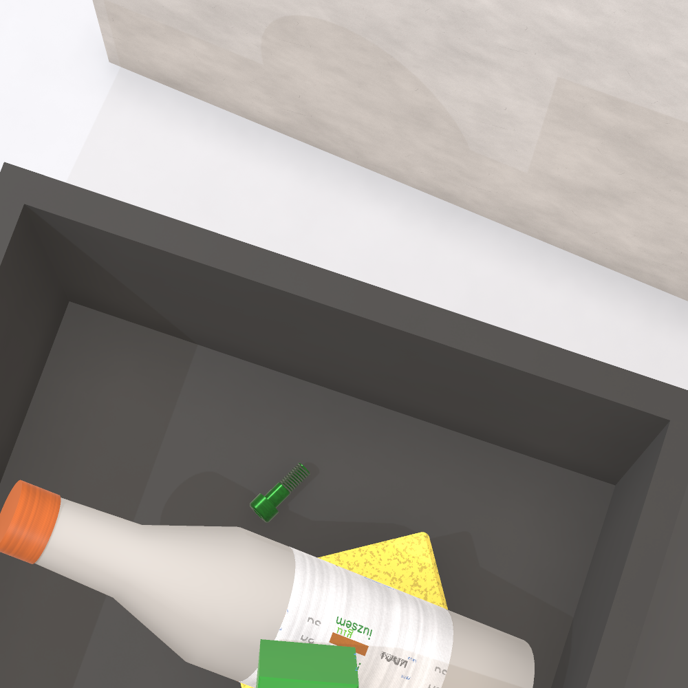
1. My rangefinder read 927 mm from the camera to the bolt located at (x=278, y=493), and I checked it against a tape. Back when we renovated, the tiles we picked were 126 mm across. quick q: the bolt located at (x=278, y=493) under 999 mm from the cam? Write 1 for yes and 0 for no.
1
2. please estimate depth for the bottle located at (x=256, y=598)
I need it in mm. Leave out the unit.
812
